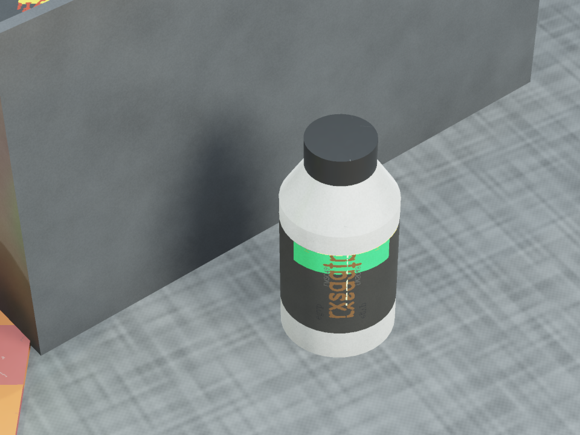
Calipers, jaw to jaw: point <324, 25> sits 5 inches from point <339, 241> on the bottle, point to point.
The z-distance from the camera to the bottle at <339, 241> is 31 inches.
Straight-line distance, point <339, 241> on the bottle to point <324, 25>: 5 inches.
